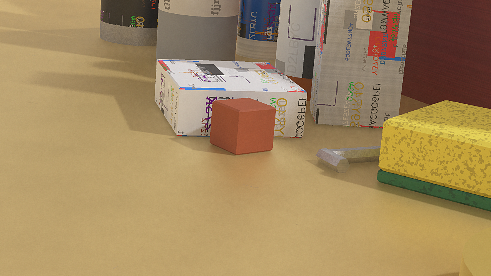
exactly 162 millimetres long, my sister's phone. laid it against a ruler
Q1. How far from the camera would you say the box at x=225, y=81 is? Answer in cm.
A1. 56.1 cm

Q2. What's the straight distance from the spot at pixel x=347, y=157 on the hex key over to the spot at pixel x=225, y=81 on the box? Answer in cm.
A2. 9.1 cm

